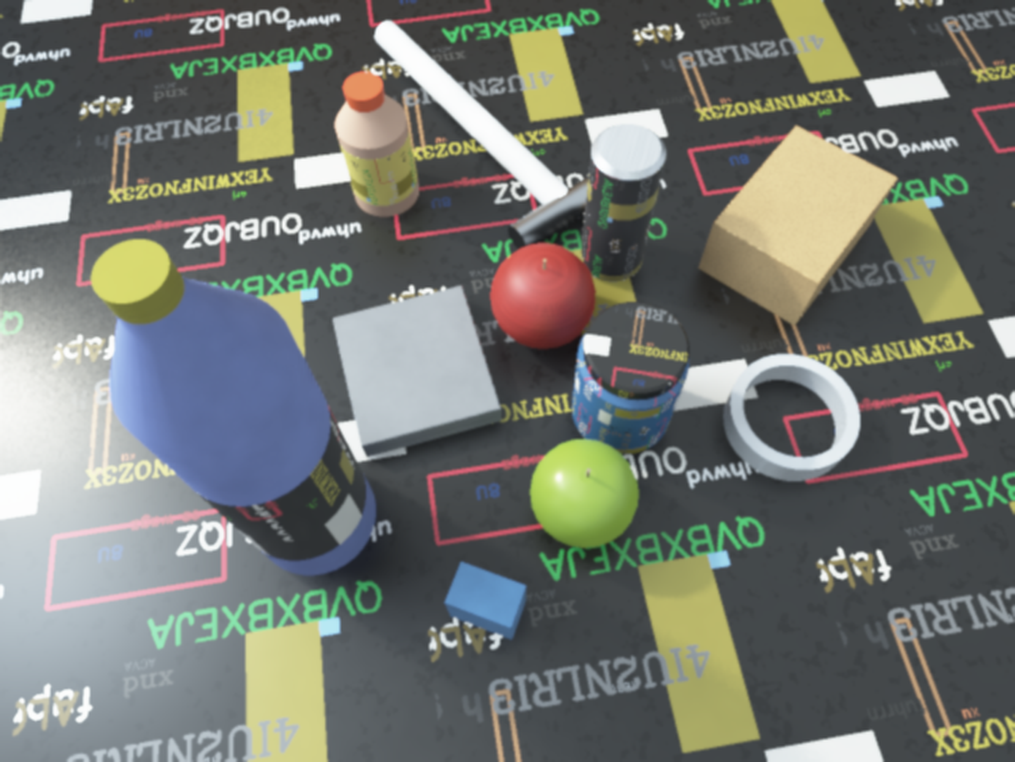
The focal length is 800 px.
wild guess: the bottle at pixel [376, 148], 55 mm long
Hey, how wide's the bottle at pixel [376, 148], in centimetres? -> 5.7 cm
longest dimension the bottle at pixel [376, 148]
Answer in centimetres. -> 12.4 cm
